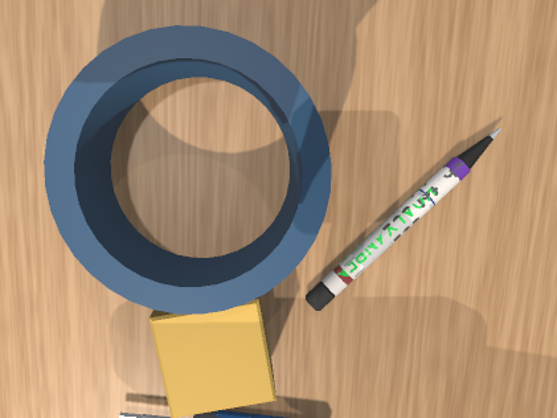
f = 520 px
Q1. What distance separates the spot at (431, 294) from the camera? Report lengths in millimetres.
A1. Around 235 mm.

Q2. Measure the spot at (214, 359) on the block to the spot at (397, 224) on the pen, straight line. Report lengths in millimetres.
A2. Around 94 mm.

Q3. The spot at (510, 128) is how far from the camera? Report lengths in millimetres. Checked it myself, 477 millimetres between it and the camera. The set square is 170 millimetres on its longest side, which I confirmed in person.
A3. 477 mm.

